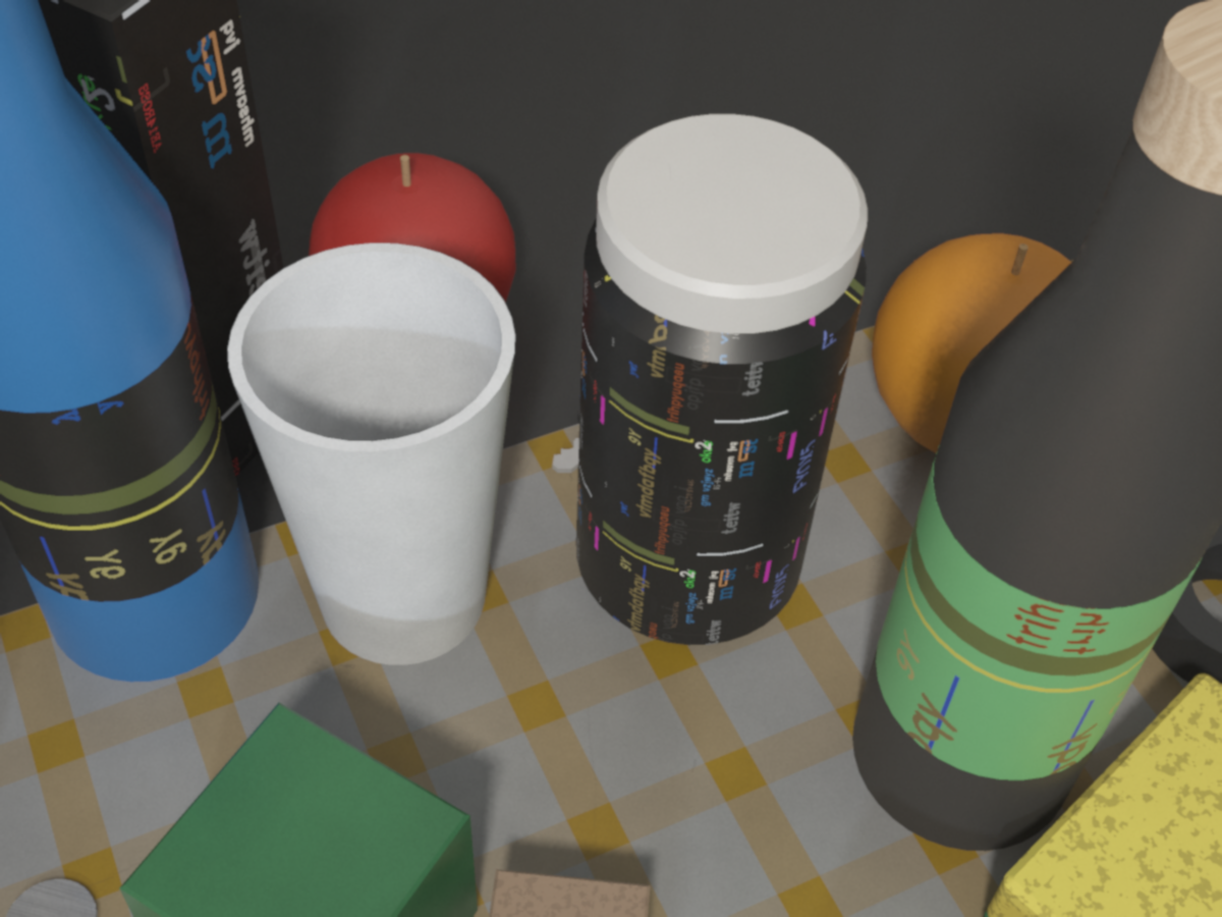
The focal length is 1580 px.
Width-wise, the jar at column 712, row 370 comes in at 0.064 m.
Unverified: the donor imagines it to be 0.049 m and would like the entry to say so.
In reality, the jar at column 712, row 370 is 0.064 m wide.
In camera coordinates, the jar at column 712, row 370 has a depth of 0.355 m.
